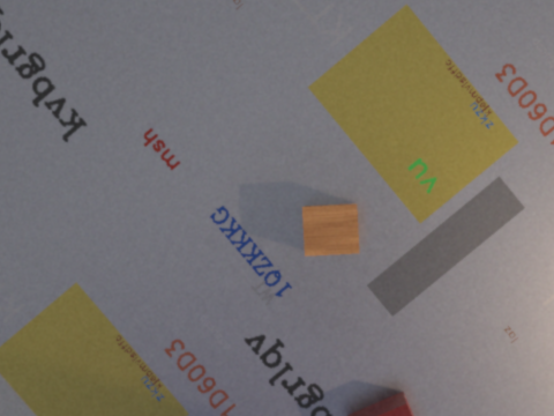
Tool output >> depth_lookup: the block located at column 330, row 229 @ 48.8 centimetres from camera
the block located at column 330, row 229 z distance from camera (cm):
48.8
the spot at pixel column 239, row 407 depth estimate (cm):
53.9
